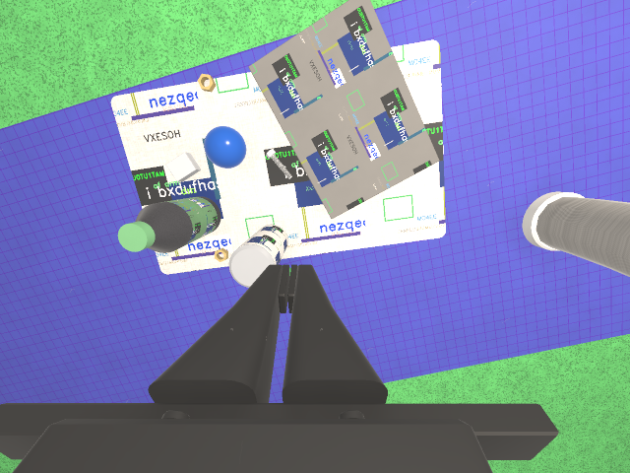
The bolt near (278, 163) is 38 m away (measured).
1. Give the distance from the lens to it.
38 m can't be right. It looks like about 38.1 cm.
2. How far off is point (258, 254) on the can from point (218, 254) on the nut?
Looks like 16.9 cm.
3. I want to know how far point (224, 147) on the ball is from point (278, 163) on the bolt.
About 7.9 cm apart.
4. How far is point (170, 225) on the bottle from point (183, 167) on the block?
Roughly 12.9 cm in a straight line.
